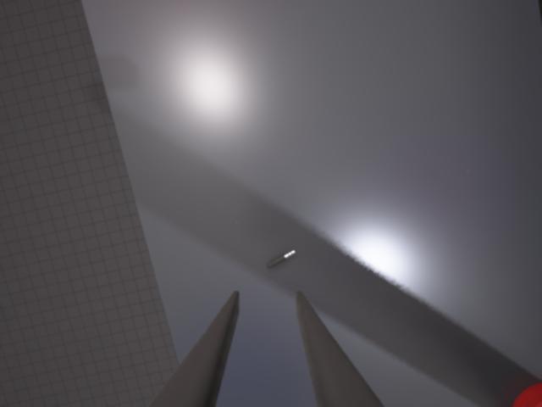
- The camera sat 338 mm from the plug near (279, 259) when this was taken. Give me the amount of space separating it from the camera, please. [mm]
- 338 mm from the camera.
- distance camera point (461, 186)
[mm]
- 340 mm.
